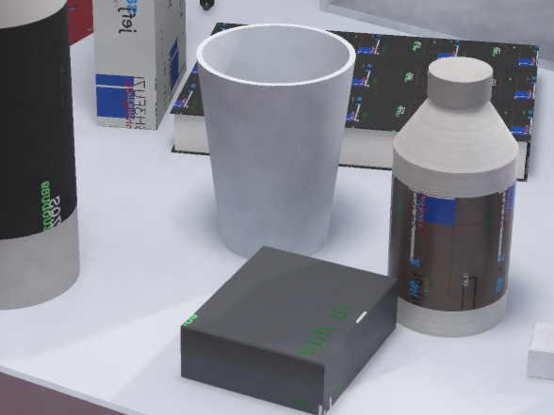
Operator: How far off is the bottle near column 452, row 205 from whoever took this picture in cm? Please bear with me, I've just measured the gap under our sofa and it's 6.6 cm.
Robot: Roughly 83.3 centimetres.
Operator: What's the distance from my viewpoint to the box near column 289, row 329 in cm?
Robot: Roughly 81.7 centimetres.
